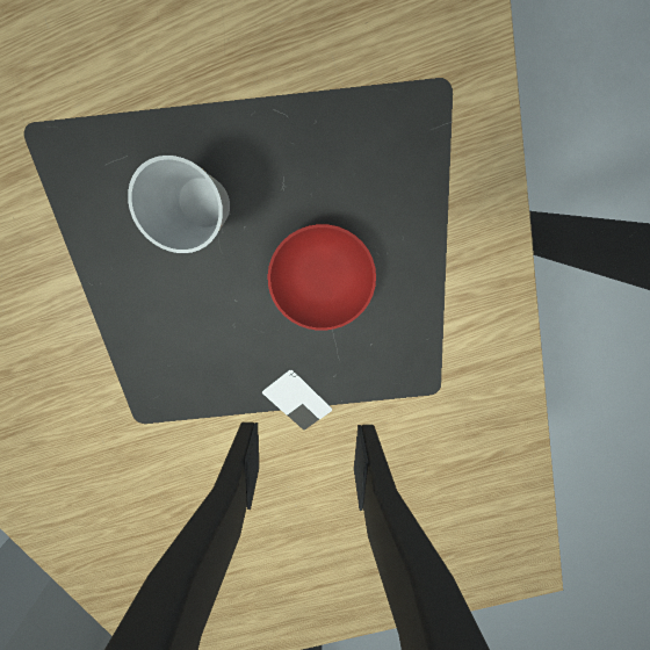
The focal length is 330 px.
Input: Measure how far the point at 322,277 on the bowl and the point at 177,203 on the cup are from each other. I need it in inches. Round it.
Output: 7 inches
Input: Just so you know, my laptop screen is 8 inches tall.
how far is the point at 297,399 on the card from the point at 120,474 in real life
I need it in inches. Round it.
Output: 12 inches
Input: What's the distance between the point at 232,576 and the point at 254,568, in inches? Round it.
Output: 2 inches
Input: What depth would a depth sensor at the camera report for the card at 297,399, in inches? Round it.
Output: 18 inches
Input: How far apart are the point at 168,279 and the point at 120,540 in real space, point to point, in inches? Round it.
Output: 18 inches
